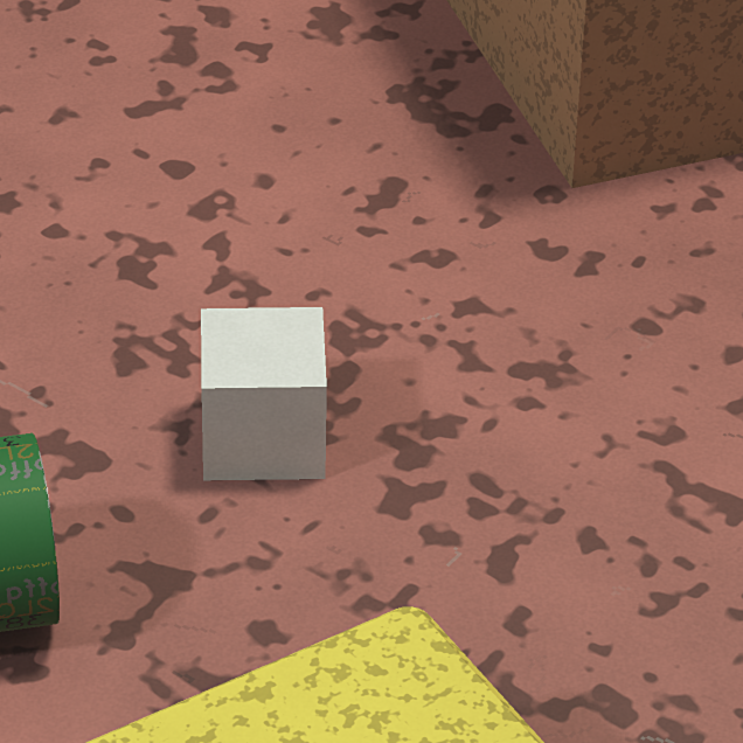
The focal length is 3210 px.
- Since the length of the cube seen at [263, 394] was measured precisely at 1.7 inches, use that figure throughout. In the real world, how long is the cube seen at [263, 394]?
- 1.7 inches
